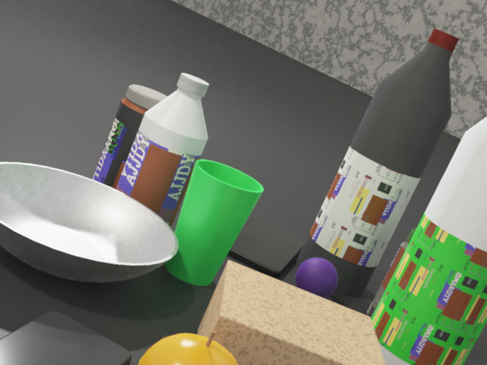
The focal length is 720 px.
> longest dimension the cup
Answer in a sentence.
I'd put the cup at 12.1 cm.
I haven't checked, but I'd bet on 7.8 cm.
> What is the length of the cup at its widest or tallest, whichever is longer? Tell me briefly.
Around 12.1 cm, longest side.
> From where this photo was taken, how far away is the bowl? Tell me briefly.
68.6 cm from the camera.
